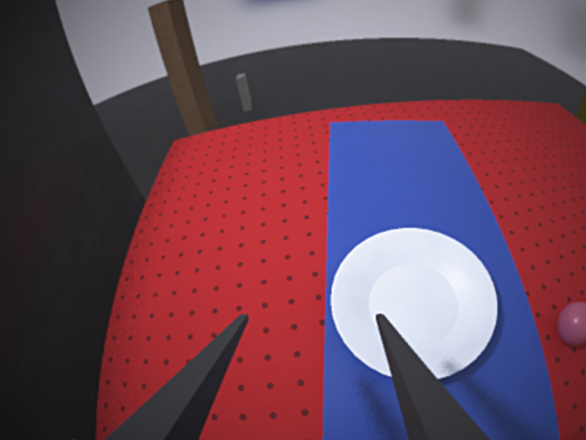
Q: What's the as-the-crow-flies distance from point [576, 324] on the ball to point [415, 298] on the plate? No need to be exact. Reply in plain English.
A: About 7 inches apart.
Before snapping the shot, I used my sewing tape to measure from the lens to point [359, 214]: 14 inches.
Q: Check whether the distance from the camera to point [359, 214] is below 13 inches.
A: No
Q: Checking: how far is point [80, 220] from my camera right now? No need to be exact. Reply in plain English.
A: The camera is 18 inches from point [80, 220].
